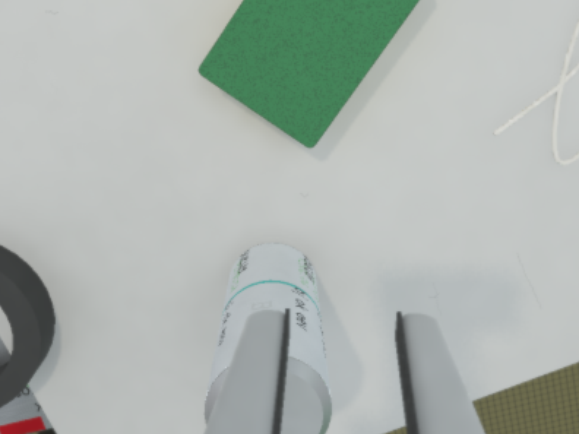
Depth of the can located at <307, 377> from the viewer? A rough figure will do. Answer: 26 centimetres
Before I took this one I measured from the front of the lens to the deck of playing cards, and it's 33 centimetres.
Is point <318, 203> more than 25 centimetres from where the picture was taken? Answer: yep
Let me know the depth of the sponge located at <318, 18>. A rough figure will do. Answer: 30 centimetres
